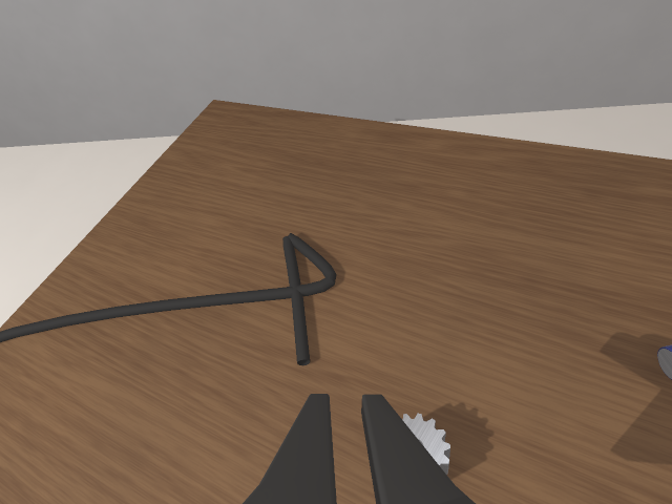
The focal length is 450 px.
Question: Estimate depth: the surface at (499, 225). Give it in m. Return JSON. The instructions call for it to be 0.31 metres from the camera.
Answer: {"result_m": 0.259}

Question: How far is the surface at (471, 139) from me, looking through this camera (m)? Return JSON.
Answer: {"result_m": 0.306}

